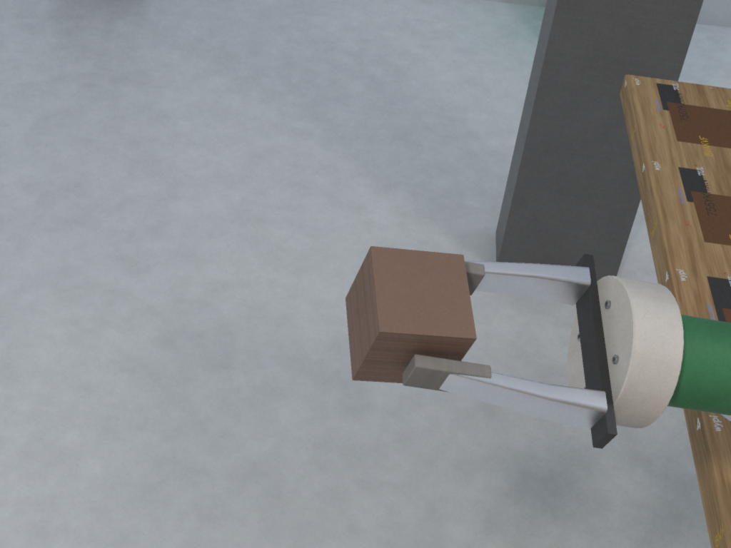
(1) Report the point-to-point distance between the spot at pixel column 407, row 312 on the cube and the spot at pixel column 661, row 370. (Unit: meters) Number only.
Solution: 0.135
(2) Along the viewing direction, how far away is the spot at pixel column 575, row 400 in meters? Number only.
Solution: 0.549
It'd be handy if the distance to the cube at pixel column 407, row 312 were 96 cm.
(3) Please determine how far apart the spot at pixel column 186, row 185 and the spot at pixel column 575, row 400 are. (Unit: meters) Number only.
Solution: 1.929
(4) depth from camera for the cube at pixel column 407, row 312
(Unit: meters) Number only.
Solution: 0.534
